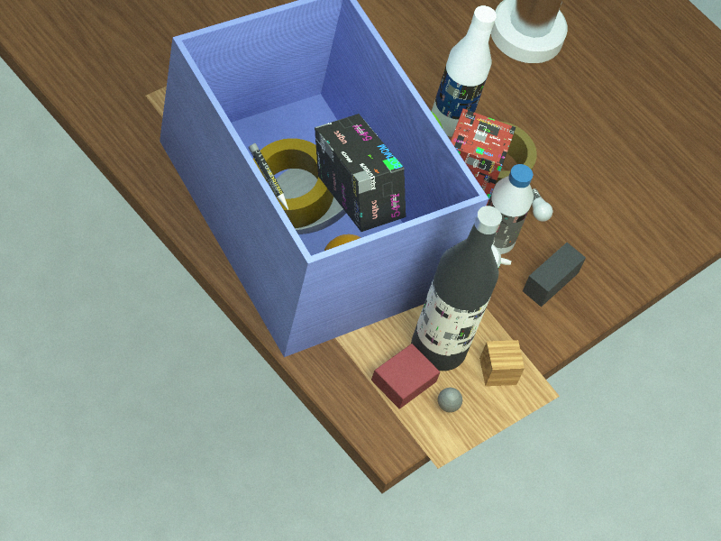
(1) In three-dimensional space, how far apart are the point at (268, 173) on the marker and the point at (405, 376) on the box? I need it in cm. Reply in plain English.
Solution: About 32 centimetres.
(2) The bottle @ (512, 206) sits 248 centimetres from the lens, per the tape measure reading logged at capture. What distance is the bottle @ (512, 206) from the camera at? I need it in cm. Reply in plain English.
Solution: Based on your figure, 248 centimetres.
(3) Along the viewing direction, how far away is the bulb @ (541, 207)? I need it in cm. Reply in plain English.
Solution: 260 centimetres from the camera.
